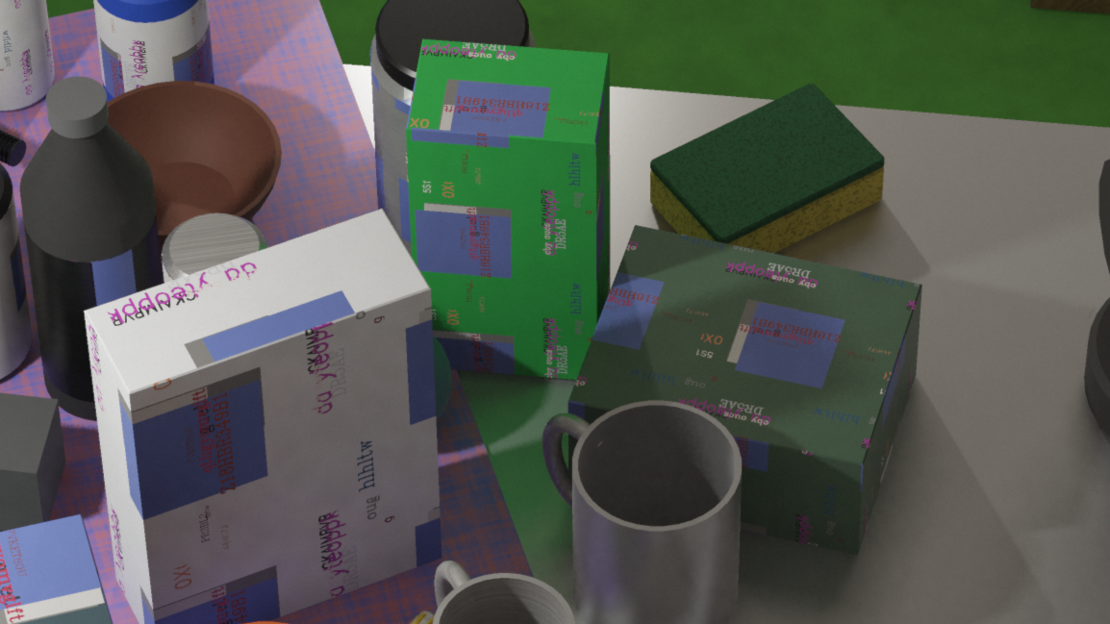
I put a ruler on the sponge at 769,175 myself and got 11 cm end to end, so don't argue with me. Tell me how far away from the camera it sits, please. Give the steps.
Actual size = 11.0 cm (given)
Opposite edges: (672, 225), (862, 133)
Size in the image = sqrt((862 - 672)^2 + (225 - 133)^2) = 211 px
Focal length: about 5090 px
Distance = focal length * actual size / size in the image = 5090 * 11.0 / 211 = 265.4 cm
